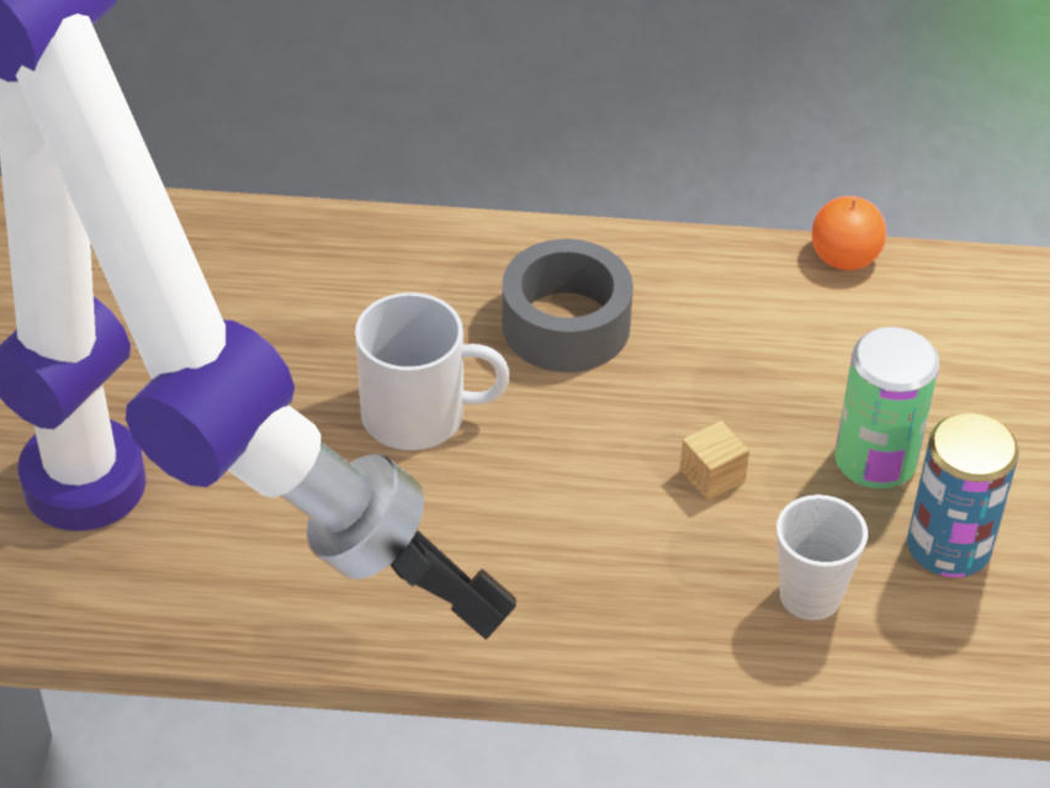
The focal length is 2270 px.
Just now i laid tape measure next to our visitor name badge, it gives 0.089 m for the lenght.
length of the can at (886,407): 0.13 m
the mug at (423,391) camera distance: 1.75 m
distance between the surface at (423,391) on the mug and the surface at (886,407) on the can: 0.35 m
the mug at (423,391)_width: 0.11 m
